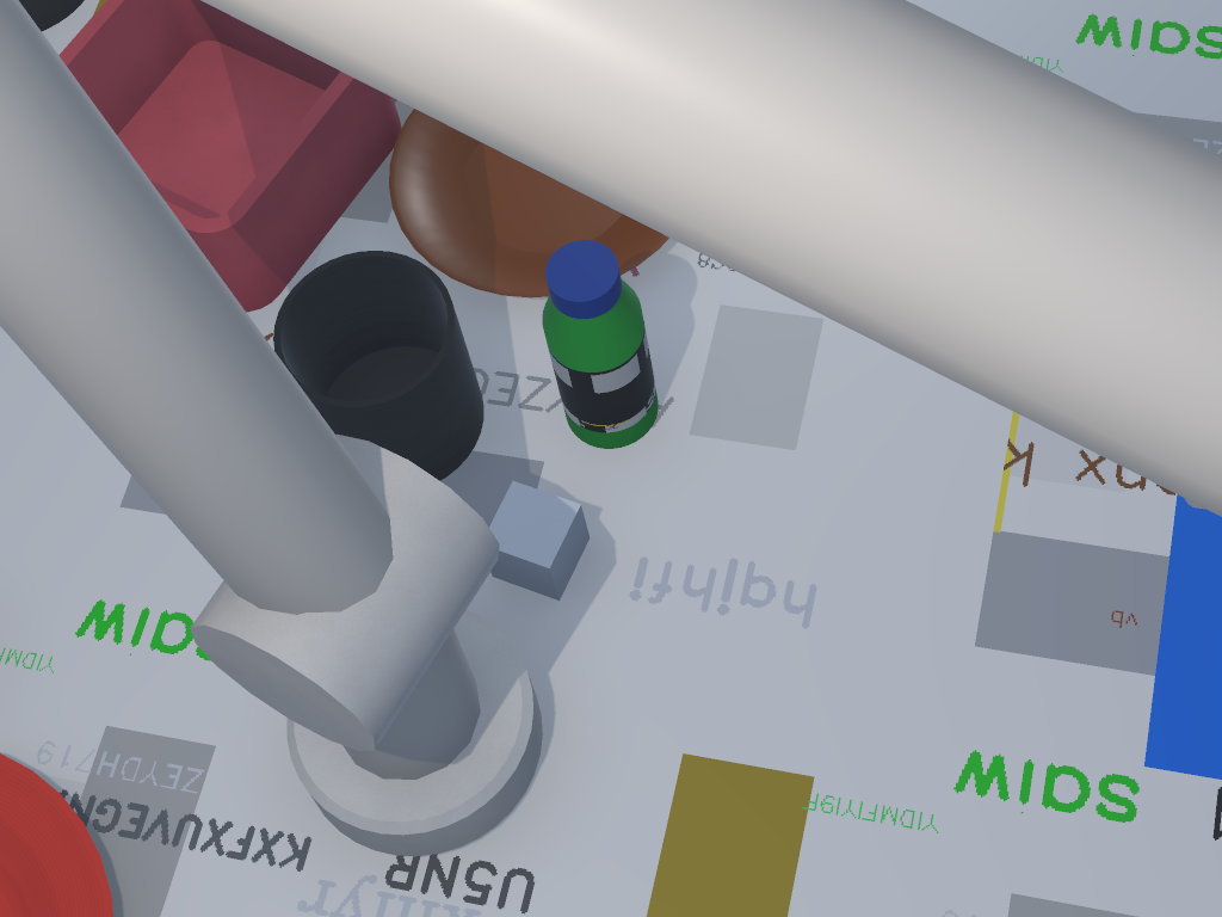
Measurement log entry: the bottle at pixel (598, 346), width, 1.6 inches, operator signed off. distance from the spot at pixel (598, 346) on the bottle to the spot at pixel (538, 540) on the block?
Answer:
I get 3.4 inches.
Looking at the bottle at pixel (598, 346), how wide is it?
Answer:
From what you told me, 1.6 inches.
